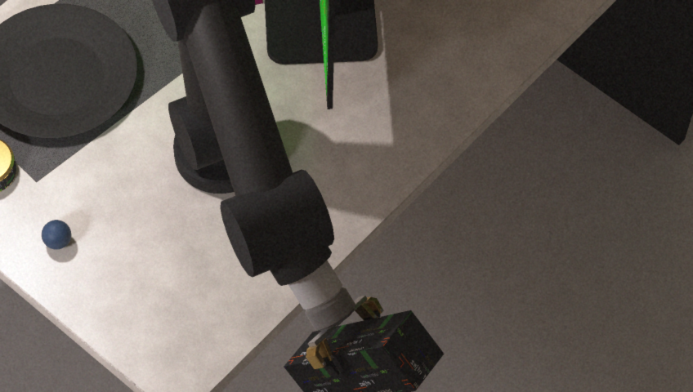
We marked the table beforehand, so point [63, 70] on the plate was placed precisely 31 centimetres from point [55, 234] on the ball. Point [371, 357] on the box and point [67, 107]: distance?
73 centimetres.
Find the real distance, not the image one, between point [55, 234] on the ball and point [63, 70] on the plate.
31 centimetres.
